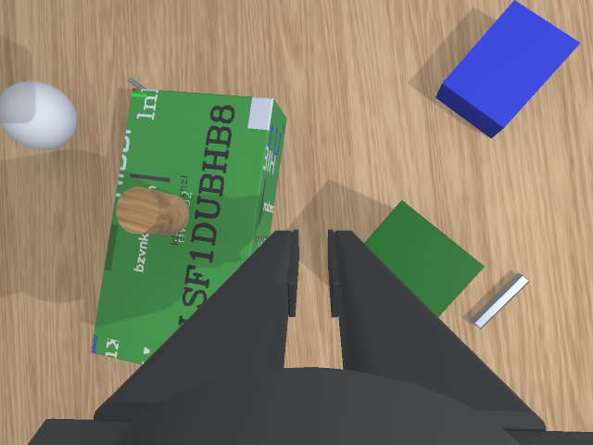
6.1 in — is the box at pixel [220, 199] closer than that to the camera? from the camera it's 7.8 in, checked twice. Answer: no
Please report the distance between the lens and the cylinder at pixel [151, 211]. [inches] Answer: 6.8
